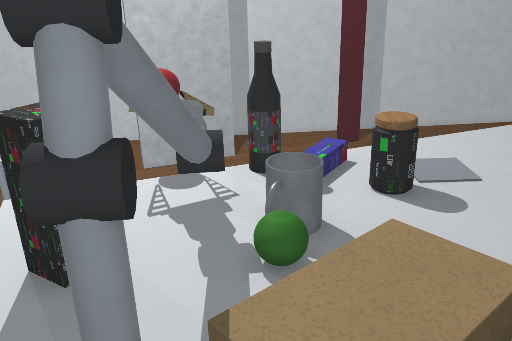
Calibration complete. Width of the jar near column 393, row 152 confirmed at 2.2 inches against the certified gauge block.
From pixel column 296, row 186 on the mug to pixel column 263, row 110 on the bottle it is 7.7 inches.
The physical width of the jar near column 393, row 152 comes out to 2.2 inches.
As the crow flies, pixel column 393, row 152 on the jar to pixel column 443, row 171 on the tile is 5.3 inches.
